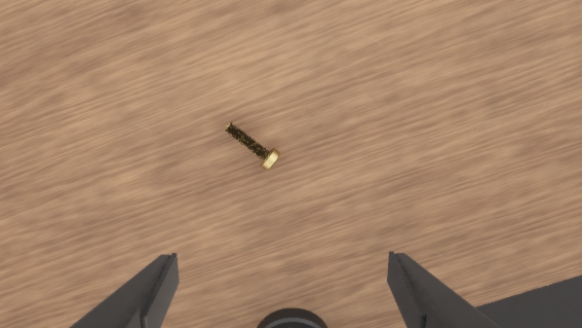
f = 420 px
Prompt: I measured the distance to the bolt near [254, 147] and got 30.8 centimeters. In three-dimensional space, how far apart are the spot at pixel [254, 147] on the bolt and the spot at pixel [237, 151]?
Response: Straight line: 1.9 centimeters.

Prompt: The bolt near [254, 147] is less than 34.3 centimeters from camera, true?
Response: Yes

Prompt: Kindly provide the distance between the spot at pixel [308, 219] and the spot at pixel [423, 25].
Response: 17 centimeters

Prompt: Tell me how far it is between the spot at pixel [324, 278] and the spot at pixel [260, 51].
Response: 19.4 centimeters

